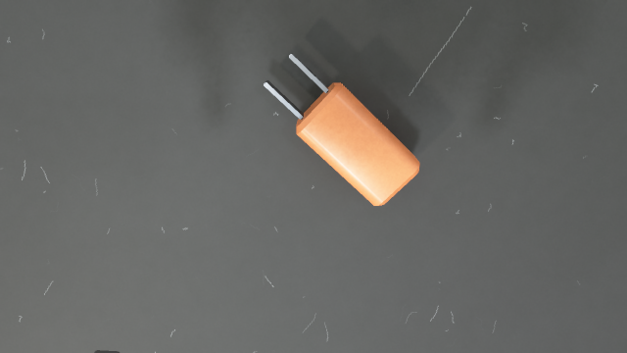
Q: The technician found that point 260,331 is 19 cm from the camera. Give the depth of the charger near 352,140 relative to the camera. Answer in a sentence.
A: The depth is 14.4 cm.
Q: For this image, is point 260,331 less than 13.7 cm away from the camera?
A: No.
